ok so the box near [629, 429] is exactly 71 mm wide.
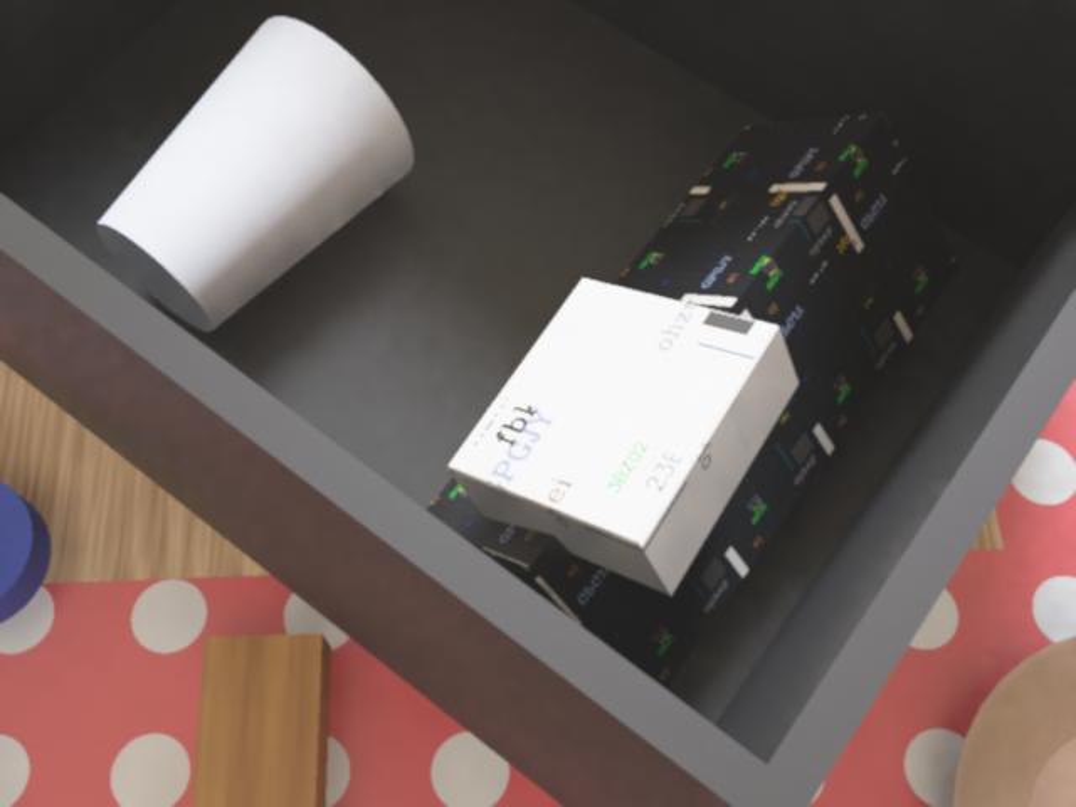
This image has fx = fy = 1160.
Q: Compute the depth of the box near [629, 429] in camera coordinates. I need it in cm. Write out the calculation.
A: Real size = 7.1 cm (from the question)
Opposite edges: (527, 358), (737, 484)
Size in pixels = √((737 - 527)² + (484 - 358)²) = 245 px
Depth = focal length × real size / size in pixels = 1160 × 7.1 / 245 = 33.6 cm
